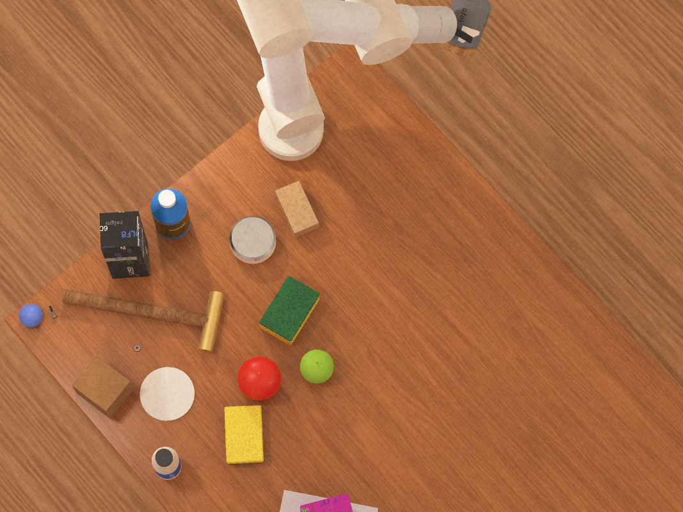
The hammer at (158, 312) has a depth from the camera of 3.27 m.
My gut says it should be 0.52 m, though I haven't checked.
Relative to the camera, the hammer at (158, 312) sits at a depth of 3.27 m.
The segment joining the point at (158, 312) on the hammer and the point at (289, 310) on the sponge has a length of 0.24 m.
